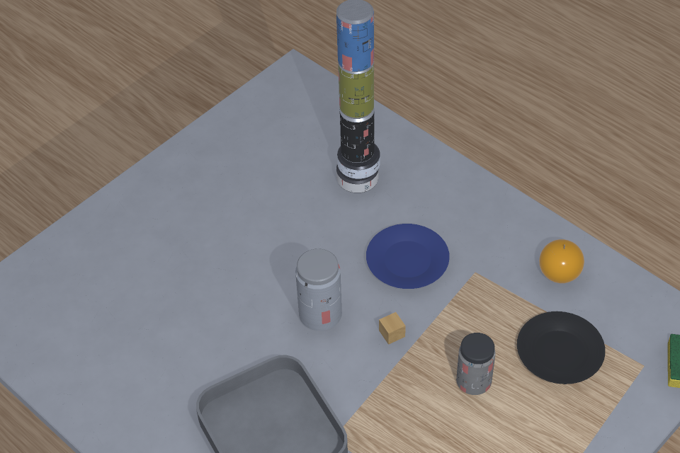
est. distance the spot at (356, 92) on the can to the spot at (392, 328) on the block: 44 centimetres
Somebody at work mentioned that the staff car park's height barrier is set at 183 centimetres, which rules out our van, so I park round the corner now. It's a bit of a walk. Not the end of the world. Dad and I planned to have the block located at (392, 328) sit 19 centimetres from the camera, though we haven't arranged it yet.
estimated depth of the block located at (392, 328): 223 centimetres
